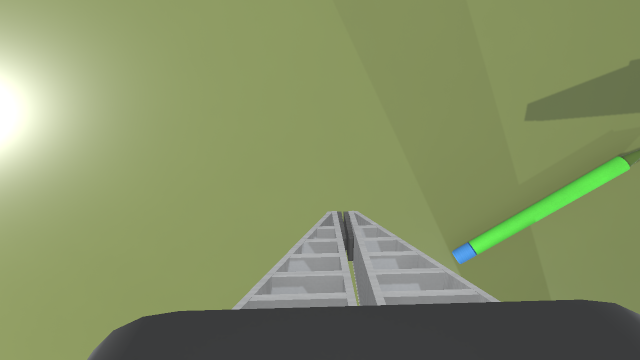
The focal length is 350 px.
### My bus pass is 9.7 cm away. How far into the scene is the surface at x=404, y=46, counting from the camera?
I'd estimate 20.4 cm.

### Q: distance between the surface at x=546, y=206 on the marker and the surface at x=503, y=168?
Approximately 4 cm.

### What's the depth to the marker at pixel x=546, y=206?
Maybe 23.9 cm.

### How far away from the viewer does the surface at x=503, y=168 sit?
The surface at x=503, y=168 sits about 23.7 cm away.

